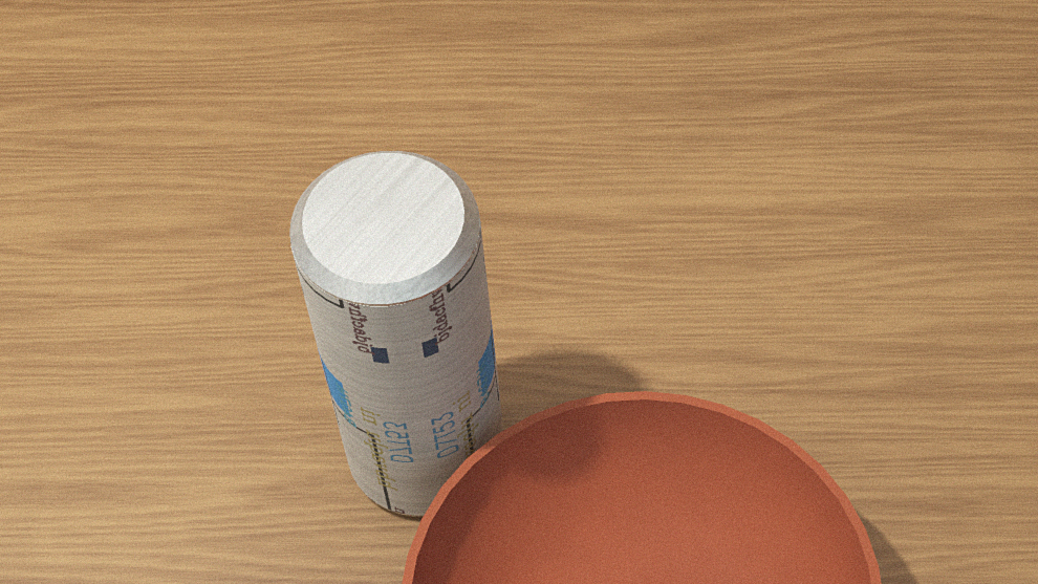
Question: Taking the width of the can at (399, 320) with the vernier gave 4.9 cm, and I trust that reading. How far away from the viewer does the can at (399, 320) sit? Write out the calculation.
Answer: Real size = 4.9 cm (given)
Endpoints: (320, 354), (489, 309)
Size in pixels = sqrt((489 - 320)**2 + (354 - 309)**2) = 175 px
Focal length ~ 1850 px
Distance from the camera = focal length * real size / size in pixels = 1850 * 4.9 / 175 = 51.8 cm
